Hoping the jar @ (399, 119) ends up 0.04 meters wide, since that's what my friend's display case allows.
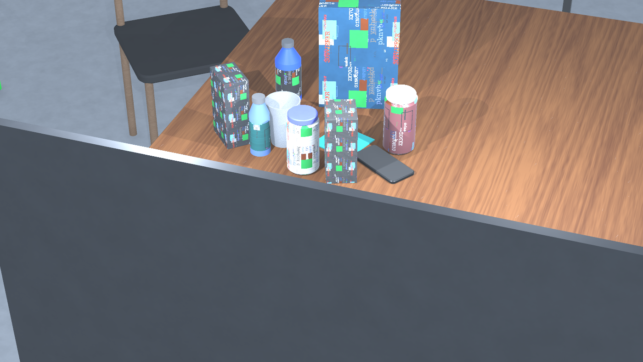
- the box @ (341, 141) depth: 2.49 meters
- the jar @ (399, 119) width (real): 0.07 meters
